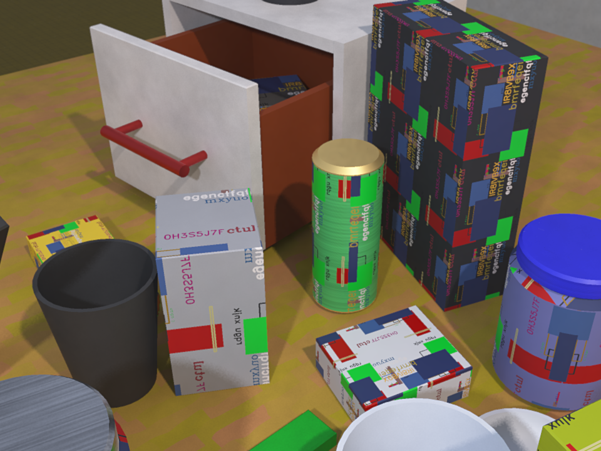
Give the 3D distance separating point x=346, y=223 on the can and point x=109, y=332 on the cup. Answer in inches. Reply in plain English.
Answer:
They're about 7.2 inches apart.
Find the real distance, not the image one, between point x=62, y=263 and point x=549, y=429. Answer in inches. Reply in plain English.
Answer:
Around 13.7 inches.
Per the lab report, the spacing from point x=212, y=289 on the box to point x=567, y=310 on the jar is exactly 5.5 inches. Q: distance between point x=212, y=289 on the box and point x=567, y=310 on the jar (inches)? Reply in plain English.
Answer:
It comes to 5.5 inches.
